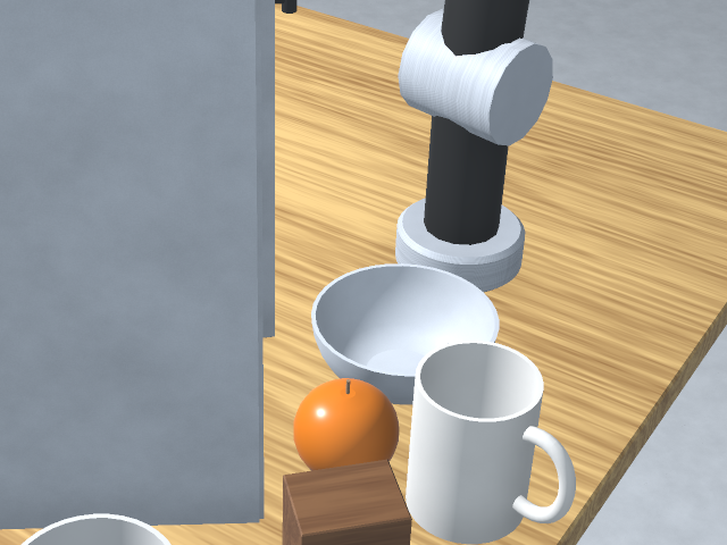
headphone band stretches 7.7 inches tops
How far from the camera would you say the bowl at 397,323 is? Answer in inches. 38.6
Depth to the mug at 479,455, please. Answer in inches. 30.6
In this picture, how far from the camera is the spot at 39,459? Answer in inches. 30.8
